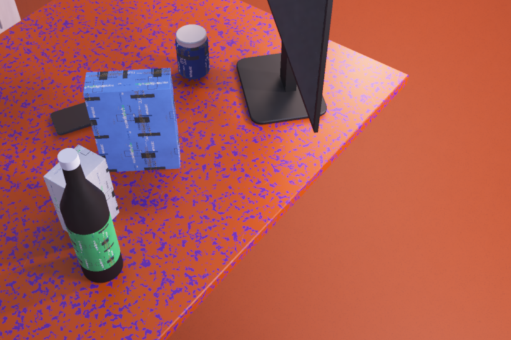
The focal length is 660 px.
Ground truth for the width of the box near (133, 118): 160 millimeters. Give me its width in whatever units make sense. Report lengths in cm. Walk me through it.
Physical size ≈ 16.0 cm (your figure)
No estimate is needed, so the answer is 16.0 cm.
